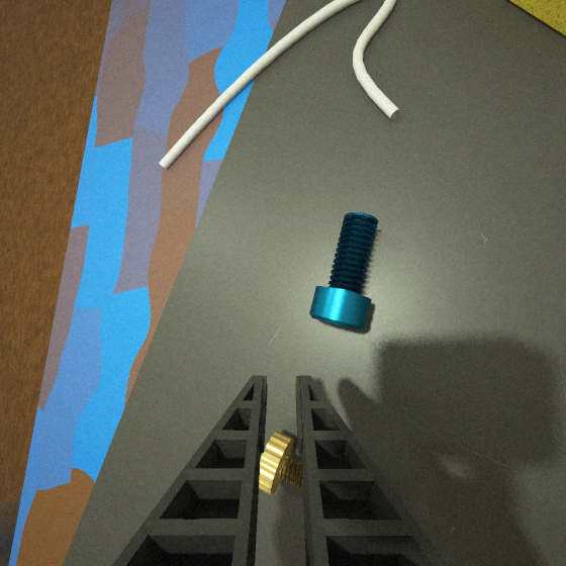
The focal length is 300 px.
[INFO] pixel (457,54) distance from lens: 18.3cm
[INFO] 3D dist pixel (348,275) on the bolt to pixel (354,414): 7.9cm
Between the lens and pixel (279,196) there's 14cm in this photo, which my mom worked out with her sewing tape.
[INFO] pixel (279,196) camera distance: 14cm
